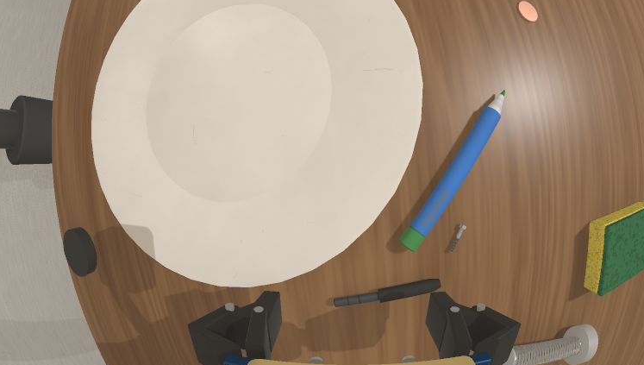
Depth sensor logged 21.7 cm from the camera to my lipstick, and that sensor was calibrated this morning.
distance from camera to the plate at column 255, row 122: 17 cm.
